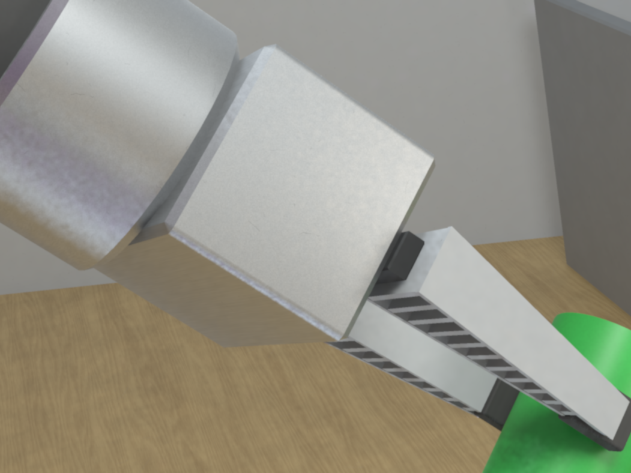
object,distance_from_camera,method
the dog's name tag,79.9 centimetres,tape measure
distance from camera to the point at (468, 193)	266.4 centimetres
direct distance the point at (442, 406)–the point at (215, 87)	184.1 centimetres
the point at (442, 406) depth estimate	215.4 centimetres
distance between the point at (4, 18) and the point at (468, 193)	235.6 centimetres
